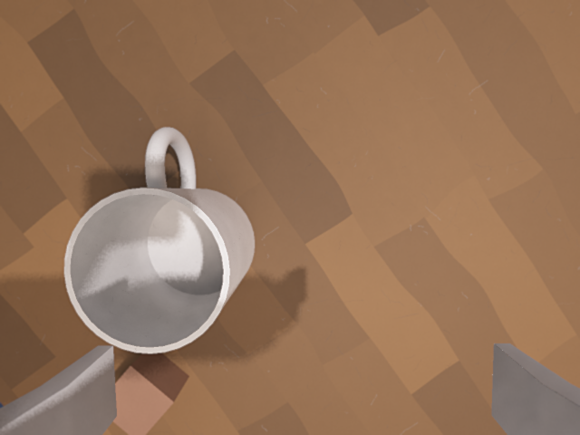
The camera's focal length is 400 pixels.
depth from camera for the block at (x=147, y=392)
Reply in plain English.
Measured from the camera, the block at (x=147, y=392) is 27.8 cm away.
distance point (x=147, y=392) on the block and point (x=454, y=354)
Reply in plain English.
Taking depth into account, point (x=147, y=392) on the block and point (x=454, y=354) are 22.7 cm apart.
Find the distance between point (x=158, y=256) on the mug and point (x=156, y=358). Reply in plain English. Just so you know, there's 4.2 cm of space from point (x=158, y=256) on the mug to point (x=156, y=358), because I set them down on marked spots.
A string stretched from point (x=158, y=256) on the mug to point (x=156, y=358) would measure 4.2 cm.
